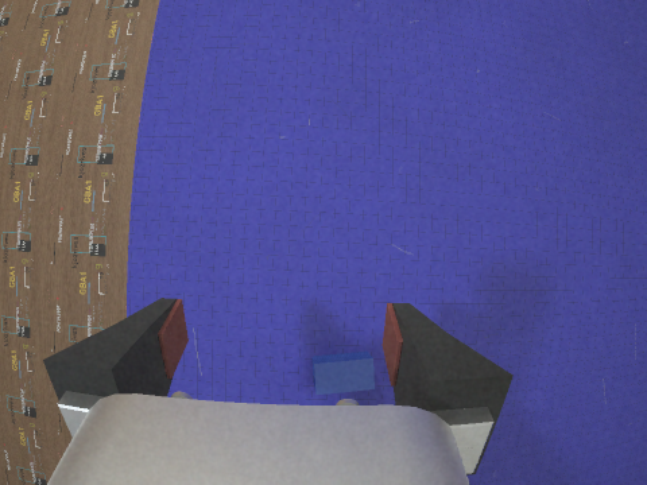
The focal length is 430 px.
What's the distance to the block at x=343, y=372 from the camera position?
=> roughly 238 mm
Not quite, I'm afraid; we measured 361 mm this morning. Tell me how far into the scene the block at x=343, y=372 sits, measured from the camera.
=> 361 mm
